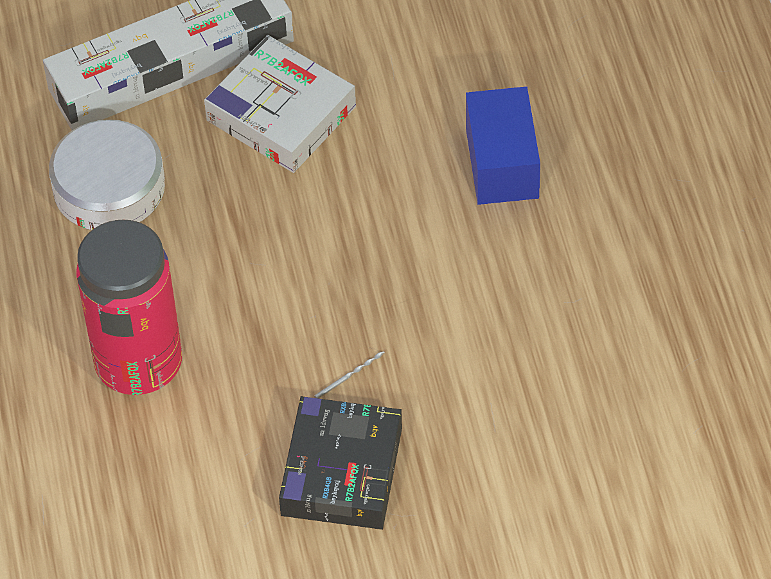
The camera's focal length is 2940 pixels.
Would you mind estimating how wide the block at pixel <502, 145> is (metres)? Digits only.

0.05

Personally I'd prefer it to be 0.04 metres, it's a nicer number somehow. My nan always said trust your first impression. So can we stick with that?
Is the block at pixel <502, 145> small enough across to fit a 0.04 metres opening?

No.

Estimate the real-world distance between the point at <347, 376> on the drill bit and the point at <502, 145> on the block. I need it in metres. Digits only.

0.21

